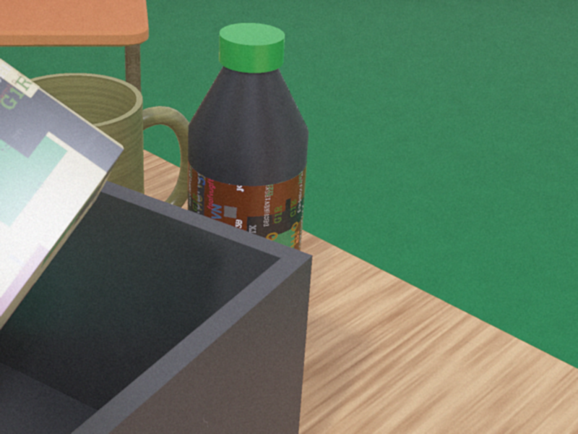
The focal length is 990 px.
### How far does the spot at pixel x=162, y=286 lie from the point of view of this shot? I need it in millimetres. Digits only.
397

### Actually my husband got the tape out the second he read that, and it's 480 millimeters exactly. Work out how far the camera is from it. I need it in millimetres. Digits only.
480

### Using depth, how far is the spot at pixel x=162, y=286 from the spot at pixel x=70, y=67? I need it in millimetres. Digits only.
3095

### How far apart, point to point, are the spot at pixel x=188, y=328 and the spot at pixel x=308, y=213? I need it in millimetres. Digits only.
2165

